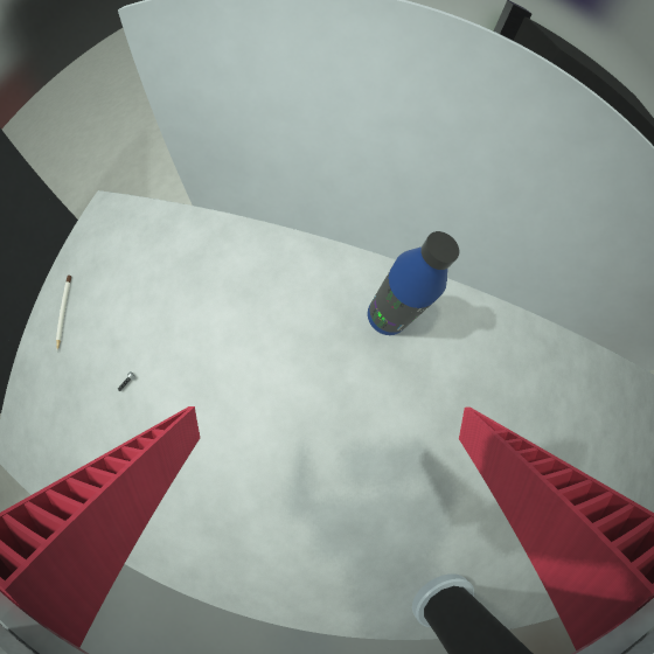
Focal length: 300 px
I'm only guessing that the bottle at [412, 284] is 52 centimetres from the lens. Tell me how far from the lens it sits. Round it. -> 26 centimetres
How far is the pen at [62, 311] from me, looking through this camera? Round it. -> 35 centimetres
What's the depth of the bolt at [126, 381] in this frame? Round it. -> 33 centimetres
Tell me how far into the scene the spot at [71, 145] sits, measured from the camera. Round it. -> 144 centimetres
